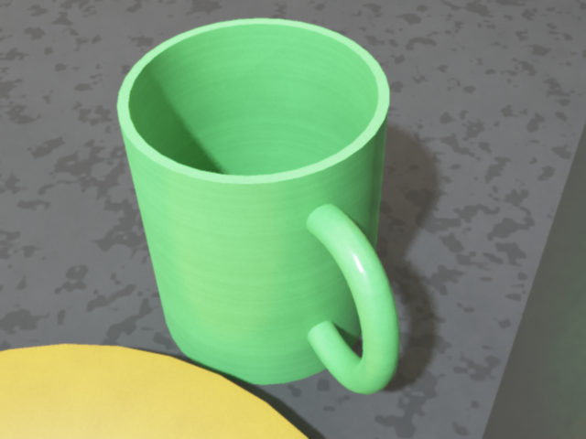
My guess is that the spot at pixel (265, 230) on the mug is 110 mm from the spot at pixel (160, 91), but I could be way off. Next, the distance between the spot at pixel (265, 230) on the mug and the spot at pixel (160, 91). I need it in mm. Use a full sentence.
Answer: The vector from the spot at pixel (265, 230) on the mug to the spot at pixel (160, 91) has a length of 67 mm.
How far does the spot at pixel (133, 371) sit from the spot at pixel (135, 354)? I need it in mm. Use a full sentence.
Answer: In the real scene, the spot at pixel (135, 354) and the spot at pixel (133, 371) are separated by 6 mm, point to point.
